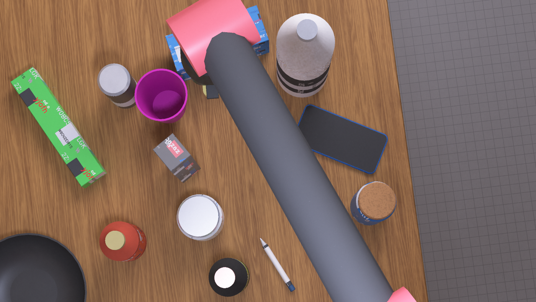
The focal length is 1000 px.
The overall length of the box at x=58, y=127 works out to 22 cm.
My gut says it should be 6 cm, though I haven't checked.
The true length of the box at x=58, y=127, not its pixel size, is 22 cm.
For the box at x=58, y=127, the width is 5 cm.
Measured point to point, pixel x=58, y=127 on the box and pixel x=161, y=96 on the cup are 18 cm apart.
